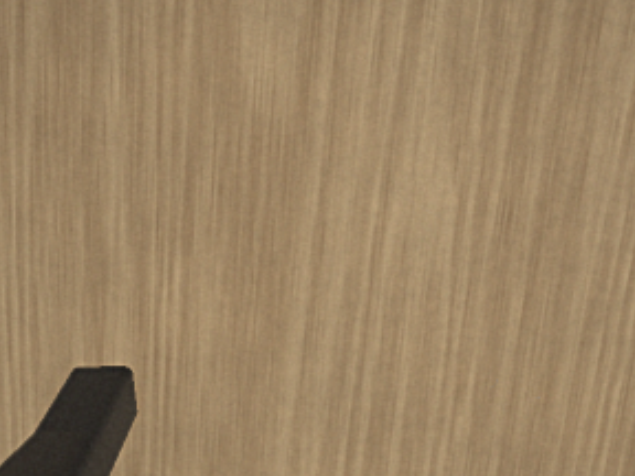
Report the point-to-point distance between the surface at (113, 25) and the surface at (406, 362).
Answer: Estimated: 14.8 cm.
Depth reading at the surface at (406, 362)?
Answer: Estimated at 32.5 cm.
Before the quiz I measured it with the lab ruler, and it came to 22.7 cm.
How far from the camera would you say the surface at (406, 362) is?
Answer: The answer is 22.7 cm.
